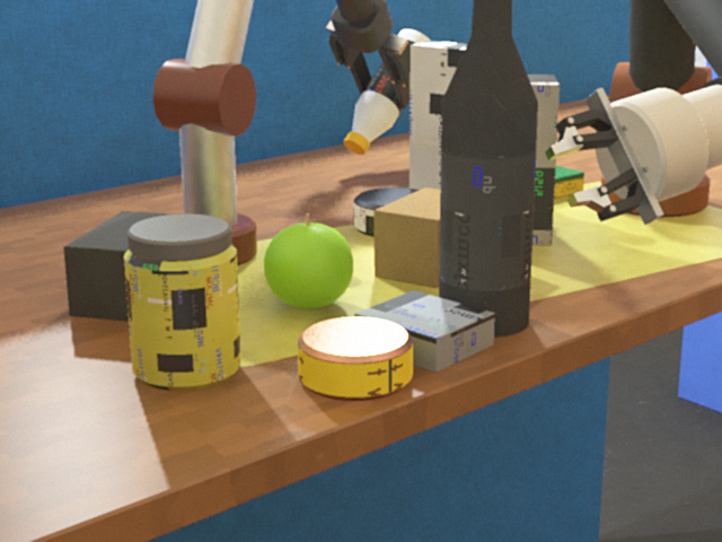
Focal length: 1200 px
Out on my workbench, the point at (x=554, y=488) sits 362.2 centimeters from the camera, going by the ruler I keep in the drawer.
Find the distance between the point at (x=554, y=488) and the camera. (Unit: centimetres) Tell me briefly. Using the given value, 362.2 centimeters.
